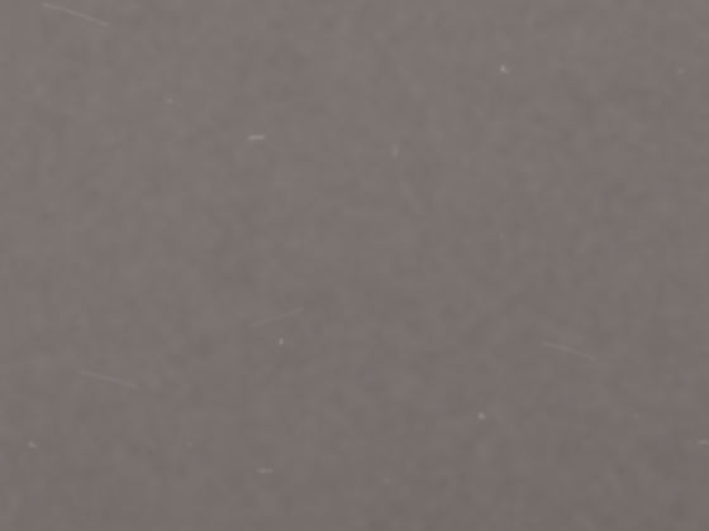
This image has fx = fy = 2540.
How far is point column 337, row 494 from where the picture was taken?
0.662 m

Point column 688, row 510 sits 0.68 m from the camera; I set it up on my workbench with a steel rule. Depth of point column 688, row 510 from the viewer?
0.68 m

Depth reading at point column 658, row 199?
0.599 m

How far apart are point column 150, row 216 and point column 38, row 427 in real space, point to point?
0.077 m

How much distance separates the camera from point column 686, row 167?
0.593 m

